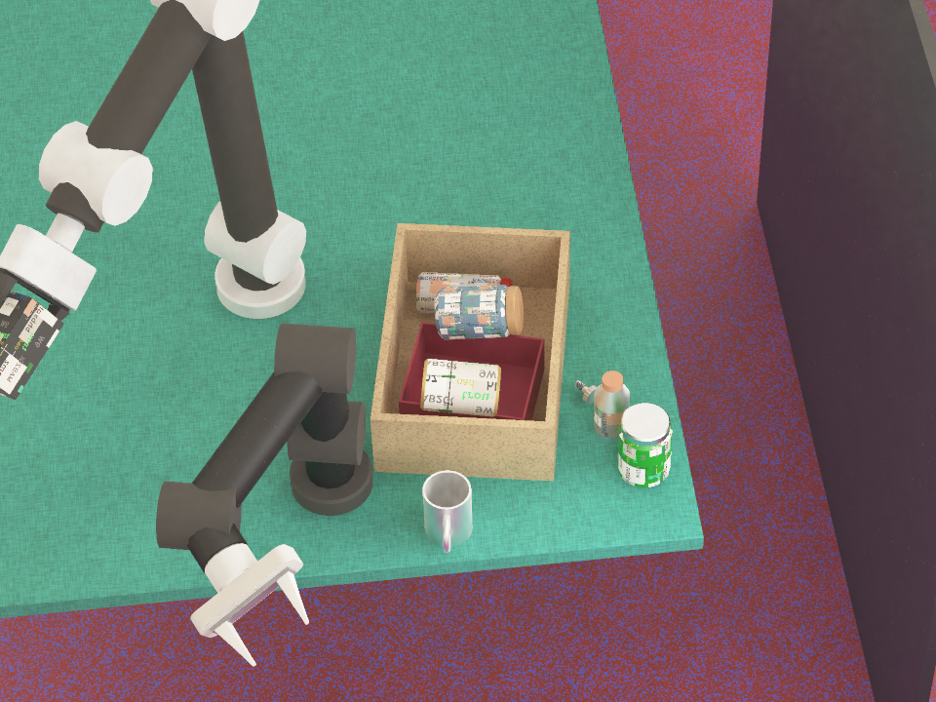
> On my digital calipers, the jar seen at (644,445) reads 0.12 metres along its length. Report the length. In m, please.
0.12
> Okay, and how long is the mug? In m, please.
0.11
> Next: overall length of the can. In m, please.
0.11
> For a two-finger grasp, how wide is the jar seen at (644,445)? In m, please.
0.07
